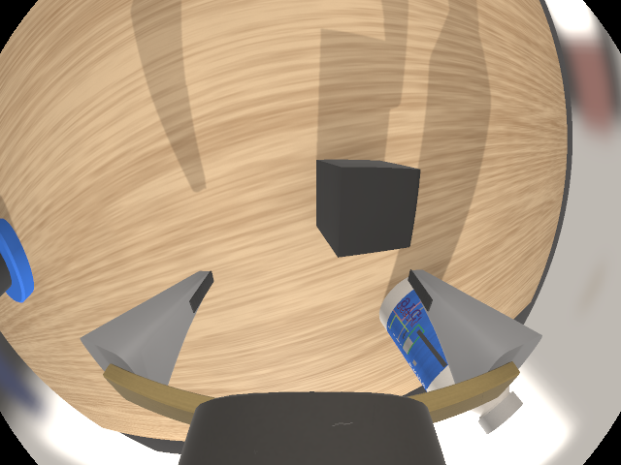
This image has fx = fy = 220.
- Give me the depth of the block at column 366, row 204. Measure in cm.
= 9.3
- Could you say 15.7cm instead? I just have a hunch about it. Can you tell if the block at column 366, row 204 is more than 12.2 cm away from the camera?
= No.
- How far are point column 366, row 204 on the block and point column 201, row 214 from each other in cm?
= 9
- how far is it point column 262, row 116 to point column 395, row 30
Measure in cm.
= 10.8
